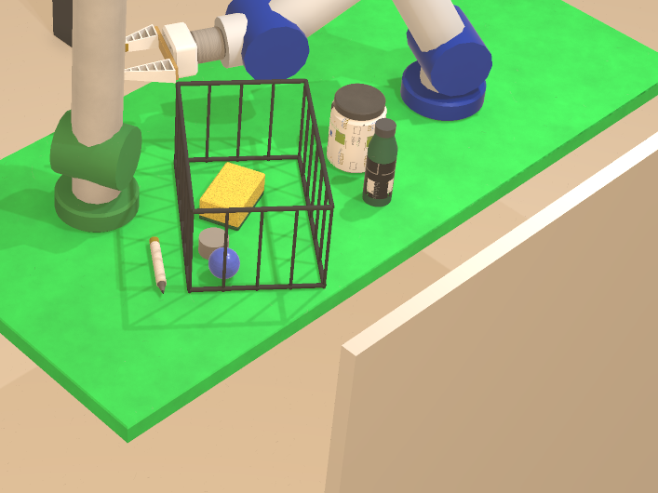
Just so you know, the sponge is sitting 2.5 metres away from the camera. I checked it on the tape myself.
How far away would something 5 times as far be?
12.5 metres.
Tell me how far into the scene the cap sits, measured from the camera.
2.44 metres.
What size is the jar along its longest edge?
0.13 metres.
